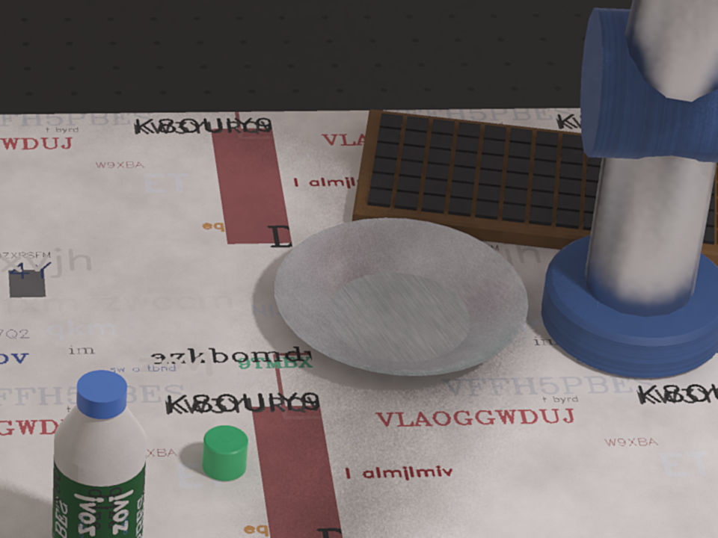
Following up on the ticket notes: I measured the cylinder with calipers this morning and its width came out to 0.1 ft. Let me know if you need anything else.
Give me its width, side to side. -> 0.1 ft
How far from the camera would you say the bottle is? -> around 6.7 ft
